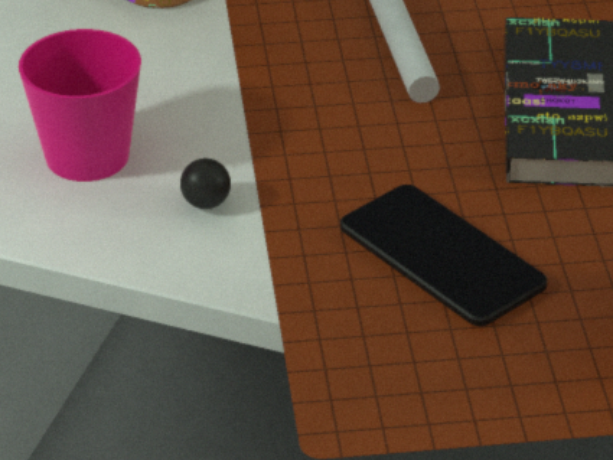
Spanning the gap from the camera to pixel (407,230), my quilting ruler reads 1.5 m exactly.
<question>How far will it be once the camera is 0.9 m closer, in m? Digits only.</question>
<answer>0.6</answer>
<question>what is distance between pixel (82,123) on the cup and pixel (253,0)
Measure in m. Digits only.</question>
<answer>0.28</answer>
